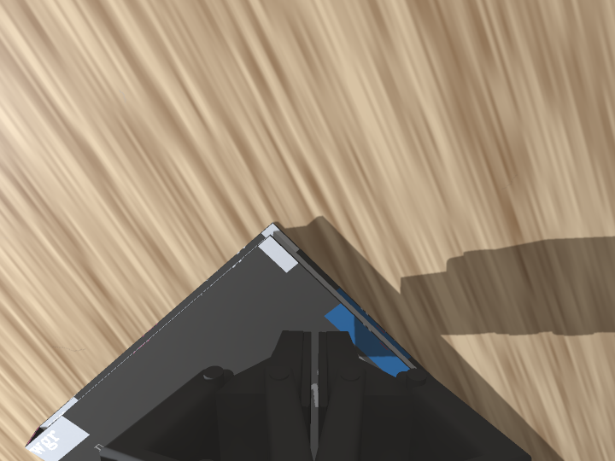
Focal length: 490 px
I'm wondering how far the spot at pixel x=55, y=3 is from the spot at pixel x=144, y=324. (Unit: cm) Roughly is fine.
10 centimeters

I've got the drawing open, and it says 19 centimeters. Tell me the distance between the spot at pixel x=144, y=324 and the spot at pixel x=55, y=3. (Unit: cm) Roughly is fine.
19 centimeters

